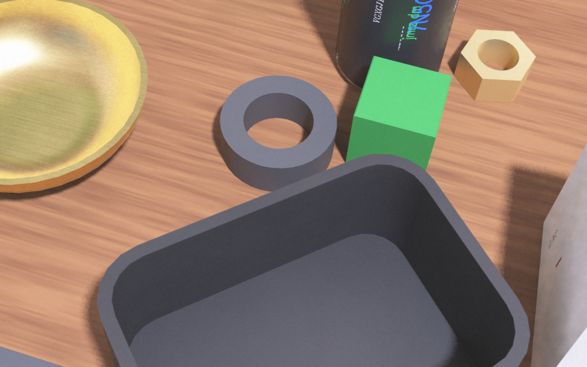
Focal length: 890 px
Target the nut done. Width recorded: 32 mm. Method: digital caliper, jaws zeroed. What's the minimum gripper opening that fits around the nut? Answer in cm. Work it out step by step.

True size ≈ 3.2 cm (from the question)
There's nothing to calculate: the width is 3.2 cm.
